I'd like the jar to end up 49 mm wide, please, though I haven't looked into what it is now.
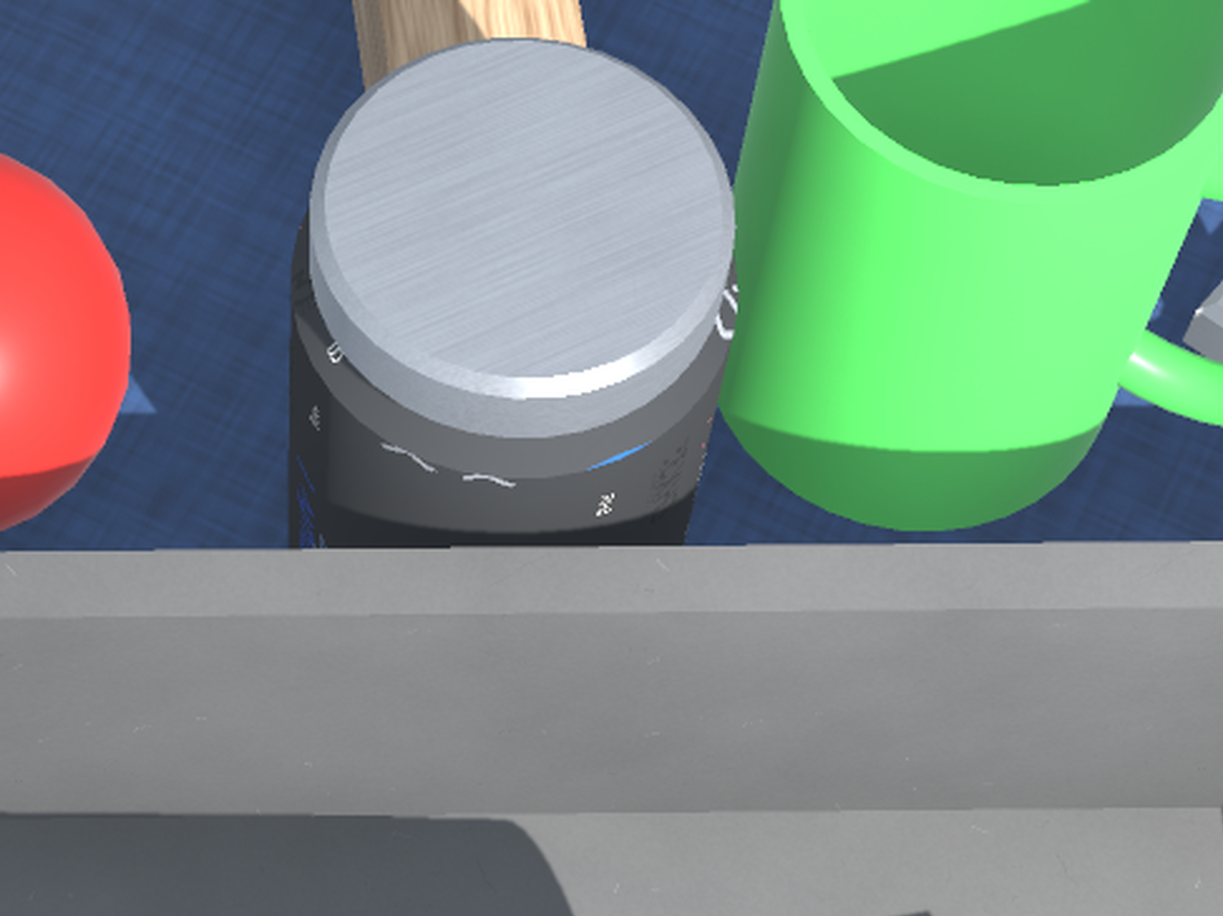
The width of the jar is 62 mm.
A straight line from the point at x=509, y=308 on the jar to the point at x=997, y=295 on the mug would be 81 mm long.
